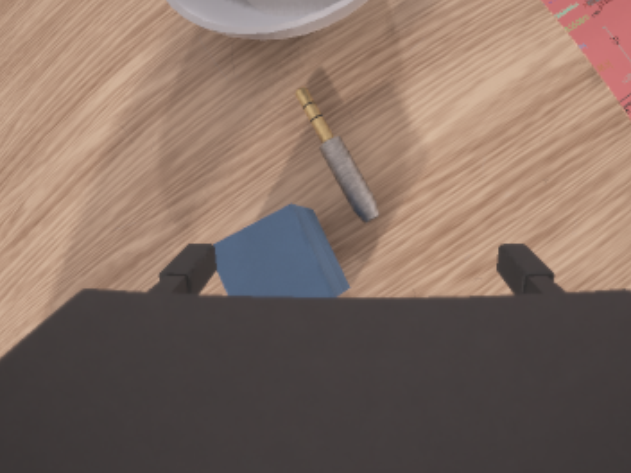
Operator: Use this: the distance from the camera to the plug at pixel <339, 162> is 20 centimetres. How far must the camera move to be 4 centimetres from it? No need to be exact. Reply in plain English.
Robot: That comes to 16 centimetres.
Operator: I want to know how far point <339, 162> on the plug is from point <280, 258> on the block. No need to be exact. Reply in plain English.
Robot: As the crow flies, point <339, 162> on the plug to point <280, 258> on the block is 5 centimetres.
